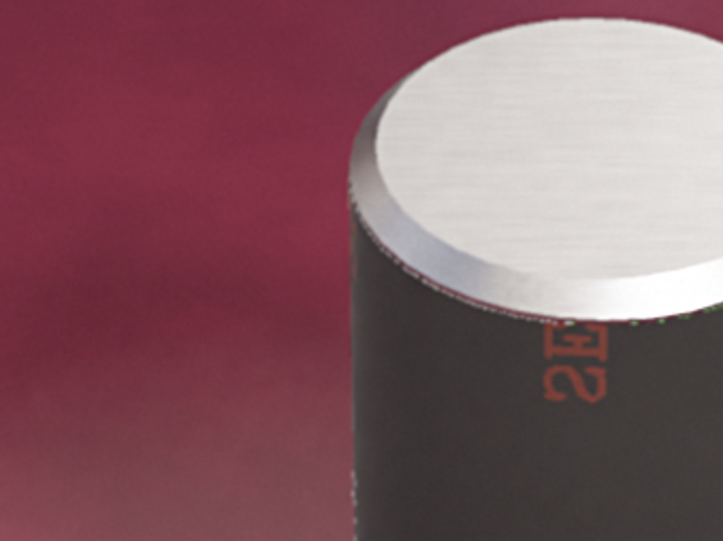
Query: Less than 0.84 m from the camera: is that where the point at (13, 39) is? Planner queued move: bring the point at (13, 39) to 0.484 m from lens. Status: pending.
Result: no
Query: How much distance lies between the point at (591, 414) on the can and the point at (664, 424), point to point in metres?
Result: ~0.011 m
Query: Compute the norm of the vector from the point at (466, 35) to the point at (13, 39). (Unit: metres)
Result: ~0.086 m
